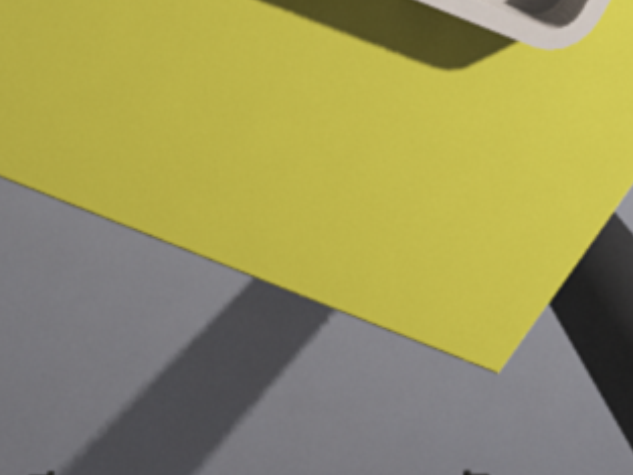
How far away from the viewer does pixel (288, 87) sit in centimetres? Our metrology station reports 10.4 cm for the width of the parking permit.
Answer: 35.6 cm
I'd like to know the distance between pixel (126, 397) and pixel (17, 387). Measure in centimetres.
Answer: 16.4 cm
